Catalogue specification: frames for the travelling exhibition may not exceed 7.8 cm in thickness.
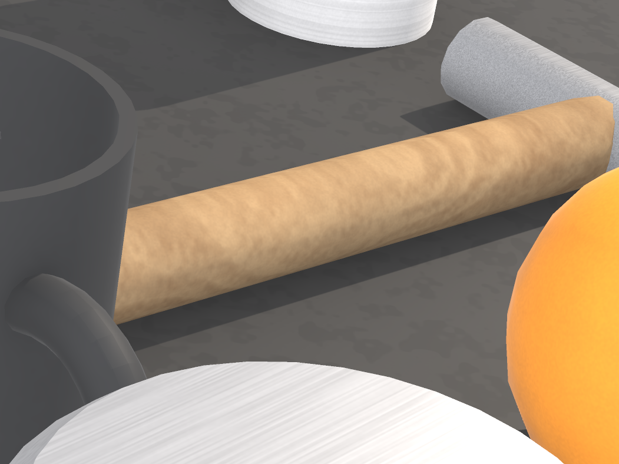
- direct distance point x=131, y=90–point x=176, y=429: 34.1 cm
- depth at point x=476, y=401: 42.6 cm
